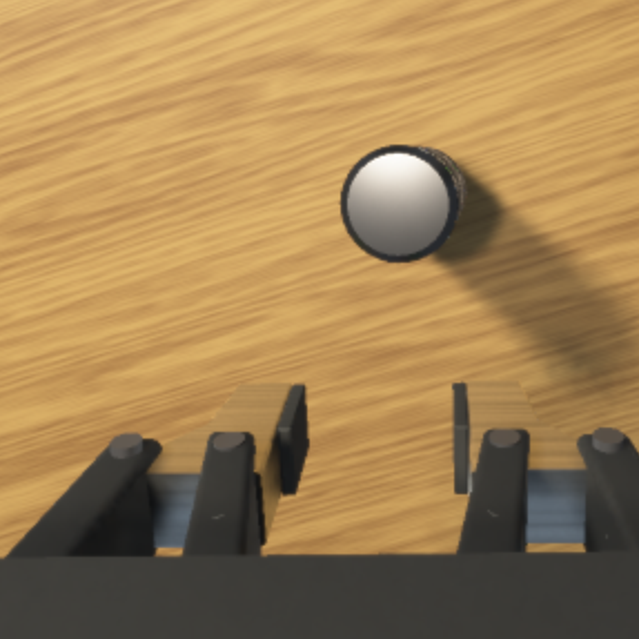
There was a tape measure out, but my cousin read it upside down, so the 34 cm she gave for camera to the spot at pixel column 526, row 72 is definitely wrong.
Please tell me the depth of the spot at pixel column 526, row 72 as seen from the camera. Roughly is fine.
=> 47 cm
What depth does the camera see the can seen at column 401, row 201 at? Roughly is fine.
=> 36 cm
